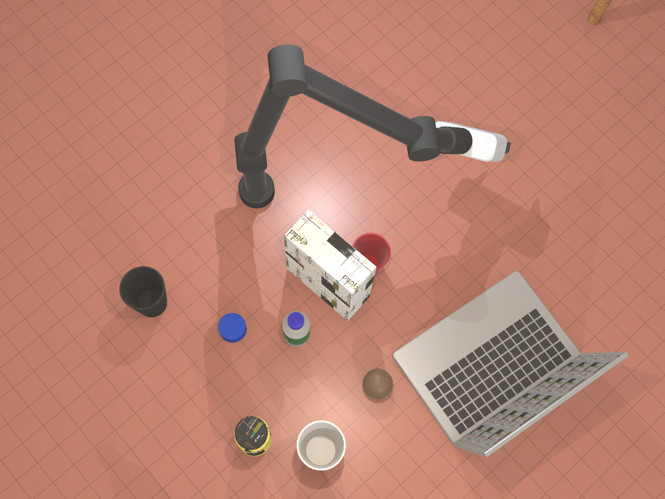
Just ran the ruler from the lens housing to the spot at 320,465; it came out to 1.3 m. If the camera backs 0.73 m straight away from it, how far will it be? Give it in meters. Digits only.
2.03

